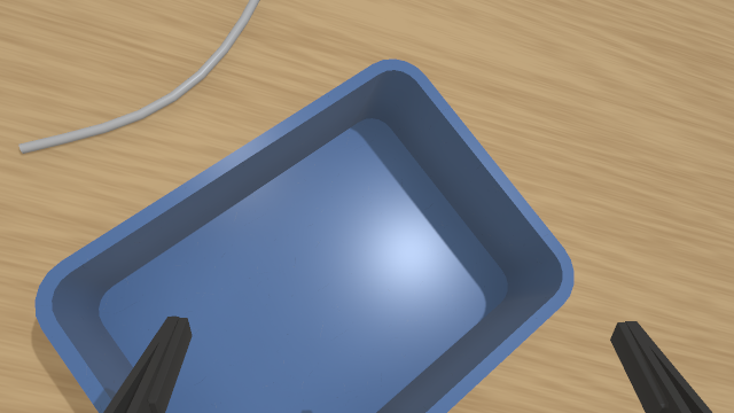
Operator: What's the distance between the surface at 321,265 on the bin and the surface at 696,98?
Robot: roughly 12.3 inches
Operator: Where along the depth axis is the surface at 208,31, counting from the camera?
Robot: roughly 13.3 inches
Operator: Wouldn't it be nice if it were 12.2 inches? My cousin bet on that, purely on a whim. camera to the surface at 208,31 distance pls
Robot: roughly 13.3 inches
